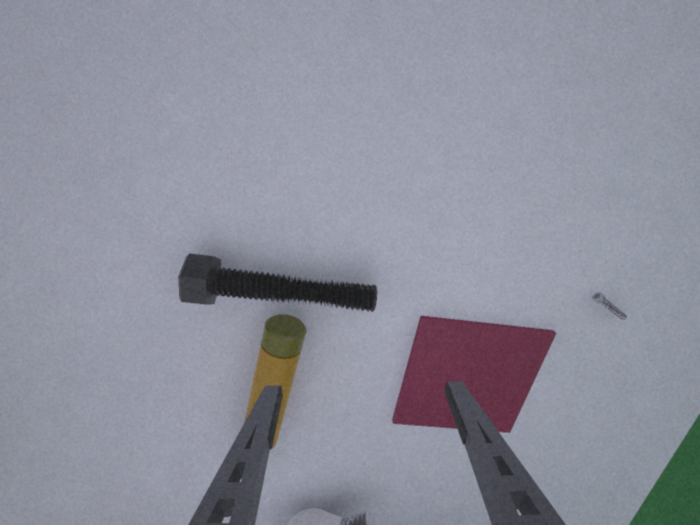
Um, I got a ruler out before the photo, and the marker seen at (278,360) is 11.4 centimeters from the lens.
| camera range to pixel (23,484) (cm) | 15.3 |
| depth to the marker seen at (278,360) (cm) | 11.4 |
